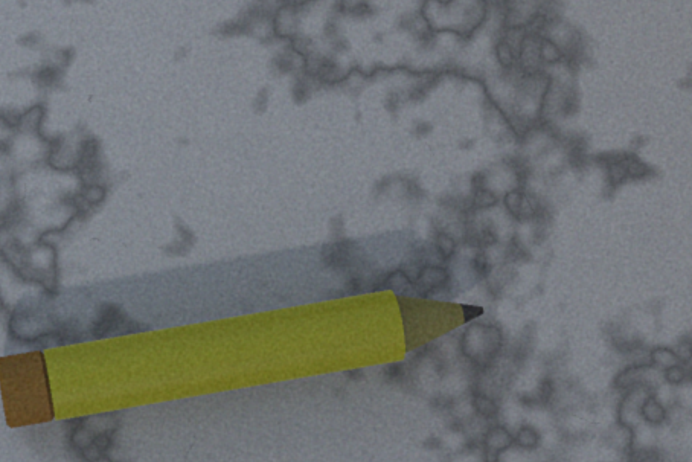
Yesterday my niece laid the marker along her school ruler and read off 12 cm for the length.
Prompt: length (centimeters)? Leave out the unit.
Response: 12

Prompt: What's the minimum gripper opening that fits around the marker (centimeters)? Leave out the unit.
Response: 1.7

